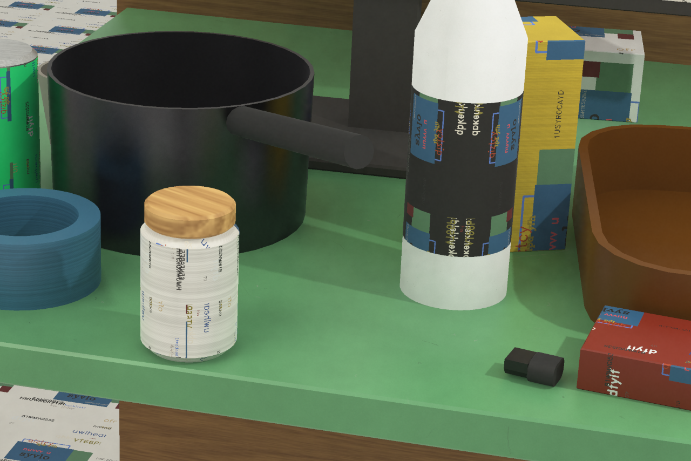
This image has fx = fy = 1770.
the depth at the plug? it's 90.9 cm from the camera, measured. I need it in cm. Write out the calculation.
Distance from the camera = 90.9 cm (your figure)
So the depth is 90.9 cm.
